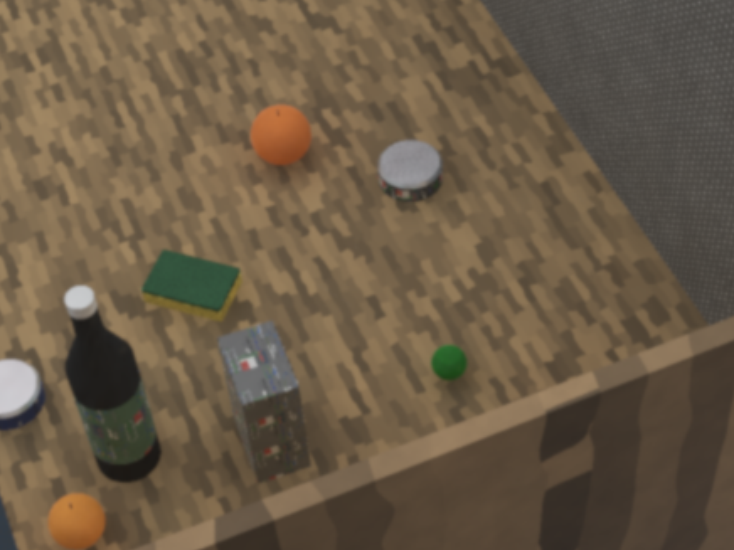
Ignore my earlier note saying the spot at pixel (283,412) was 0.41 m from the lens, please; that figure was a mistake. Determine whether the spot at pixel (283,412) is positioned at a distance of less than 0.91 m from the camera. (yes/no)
No.
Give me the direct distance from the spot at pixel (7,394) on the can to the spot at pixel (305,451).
0.37 m.
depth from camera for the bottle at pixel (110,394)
1.73 m.
